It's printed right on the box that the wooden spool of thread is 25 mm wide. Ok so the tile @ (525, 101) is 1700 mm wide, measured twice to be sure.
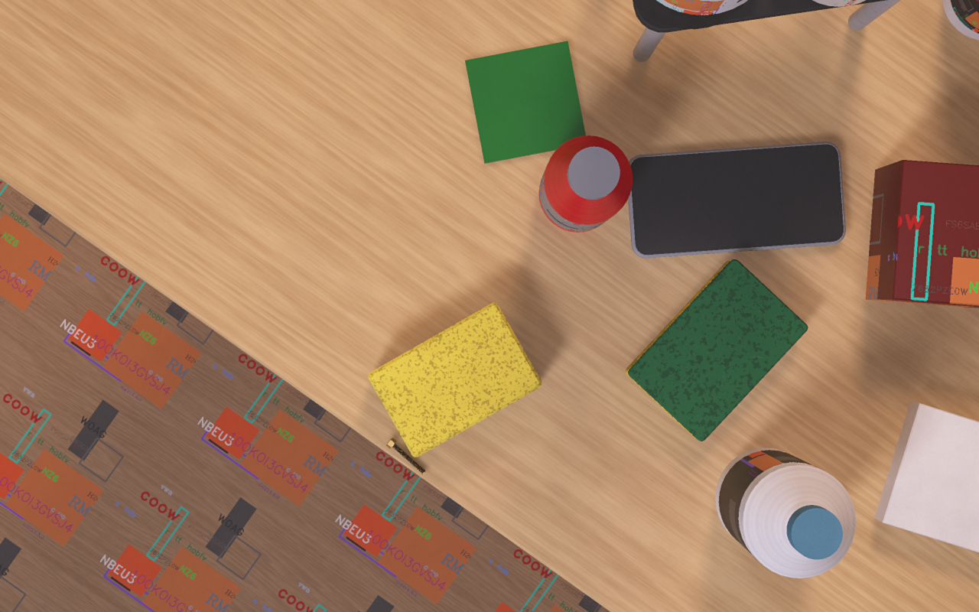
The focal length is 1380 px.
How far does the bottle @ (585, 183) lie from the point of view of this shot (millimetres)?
about 802 mm
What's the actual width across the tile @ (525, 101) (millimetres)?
About 71 mm, going by the photo. Is 1700 mm a typo?
